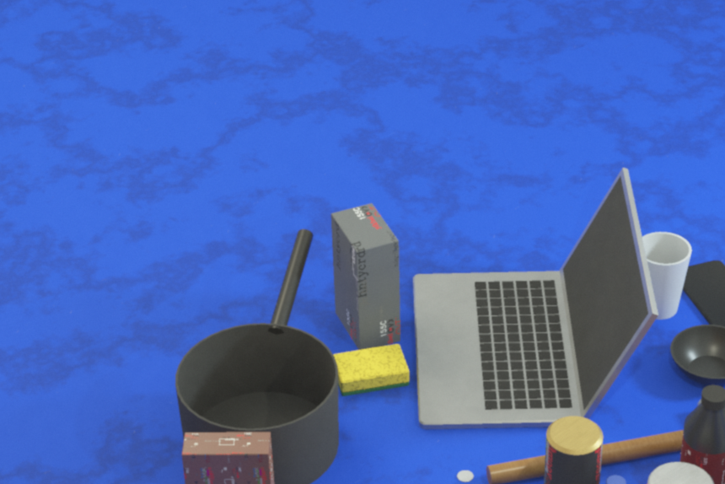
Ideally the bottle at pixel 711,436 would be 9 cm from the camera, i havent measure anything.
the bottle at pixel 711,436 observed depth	213 cm.
